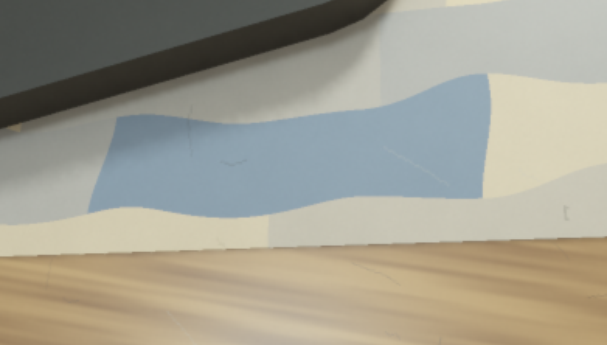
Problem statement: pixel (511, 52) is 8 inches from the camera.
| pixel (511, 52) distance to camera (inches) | 8 |
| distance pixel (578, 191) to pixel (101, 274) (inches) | 4 |
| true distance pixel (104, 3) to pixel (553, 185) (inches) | 4 |
